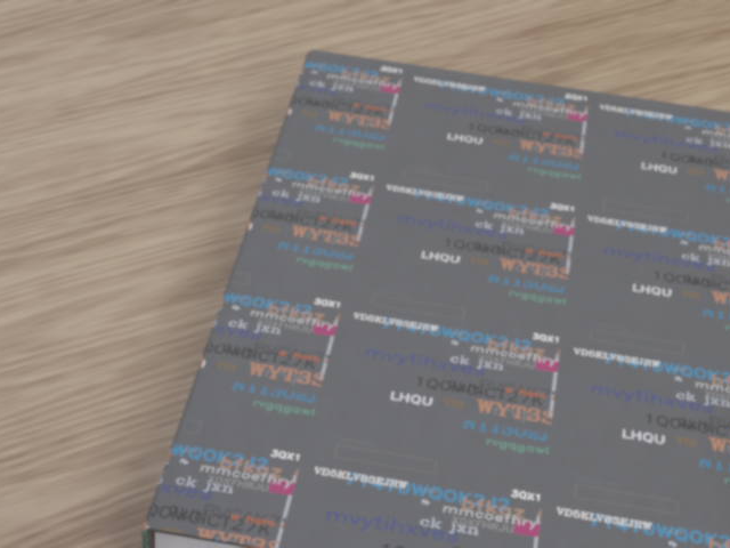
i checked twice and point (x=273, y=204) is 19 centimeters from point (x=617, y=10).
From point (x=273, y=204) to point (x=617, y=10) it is 19 centimeters.
